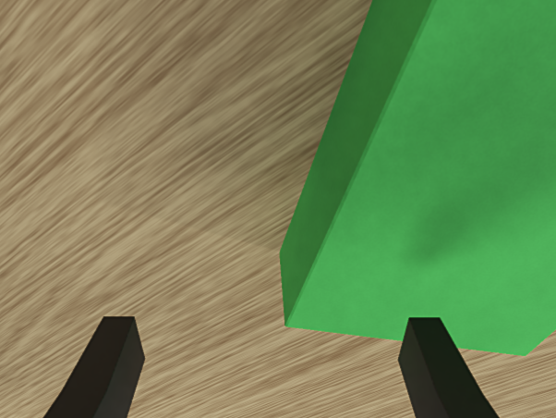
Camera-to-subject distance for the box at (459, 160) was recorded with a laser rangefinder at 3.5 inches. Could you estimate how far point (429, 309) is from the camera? 4.8 inches
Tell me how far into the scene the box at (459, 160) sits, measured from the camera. 3.5 inches
